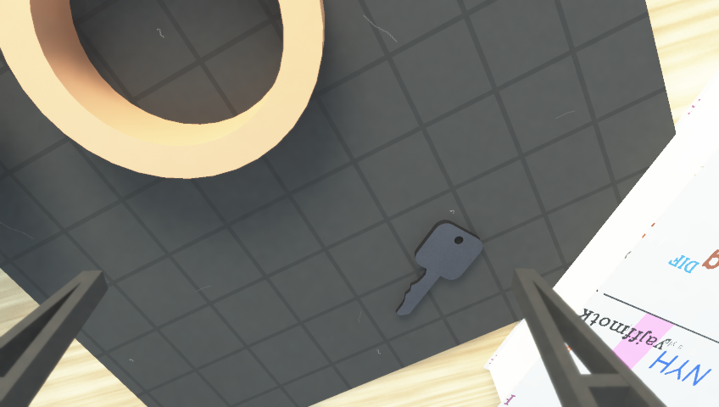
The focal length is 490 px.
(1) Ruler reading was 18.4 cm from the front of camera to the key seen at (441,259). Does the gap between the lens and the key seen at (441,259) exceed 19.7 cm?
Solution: nope
